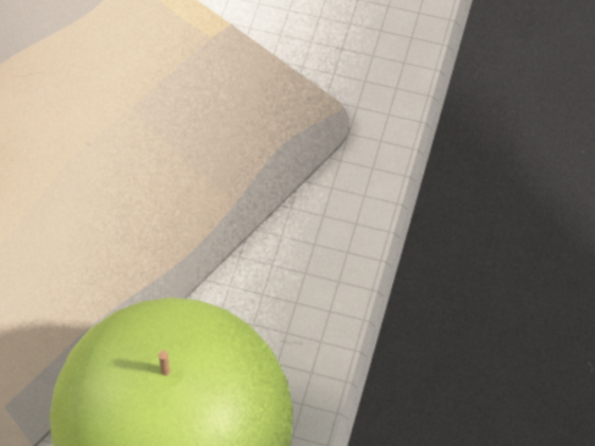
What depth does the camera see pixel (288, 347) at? 51.8cm
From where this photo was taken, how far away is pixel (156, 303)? 46.7cm
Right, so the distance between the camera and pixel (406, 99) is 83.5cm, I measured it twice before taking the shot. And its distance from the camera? 83.5cm
